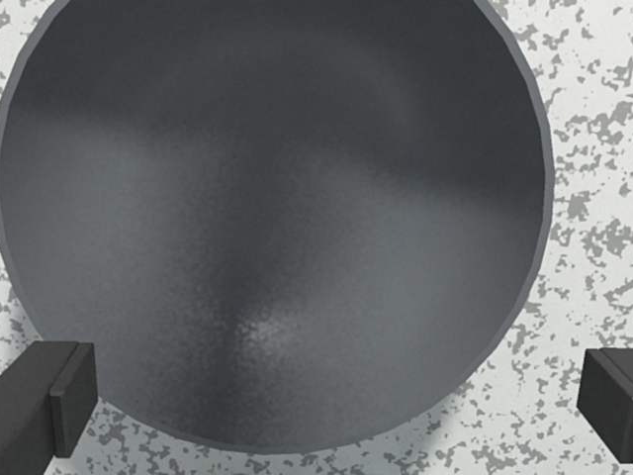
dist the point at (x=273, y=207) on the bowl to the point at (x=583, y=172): 4.8 inches.
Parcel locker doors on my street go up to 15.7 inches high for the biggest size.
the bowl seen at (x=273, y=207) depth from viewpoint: 10.4 inches.
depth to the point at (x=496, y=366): 11.5 inches.
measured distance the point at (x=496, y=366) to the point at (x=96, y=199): 7 inches.
